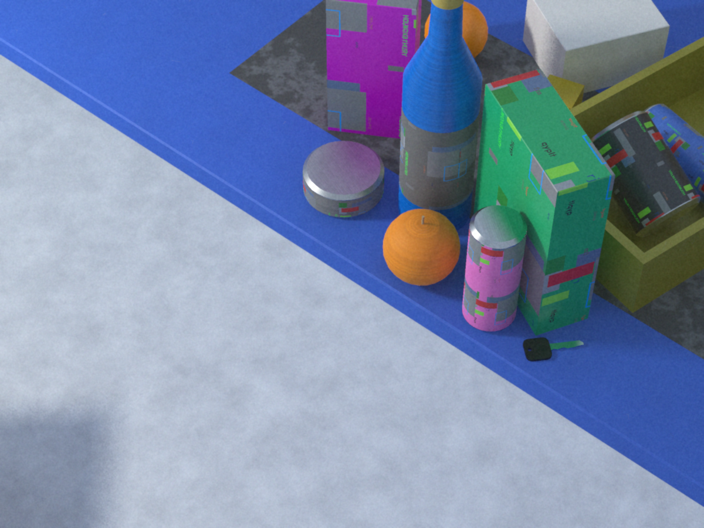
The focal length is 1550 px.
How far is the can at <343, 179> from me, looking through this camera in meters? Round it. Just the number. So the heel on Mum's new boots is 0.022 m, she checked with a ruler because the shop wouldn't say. 1.6
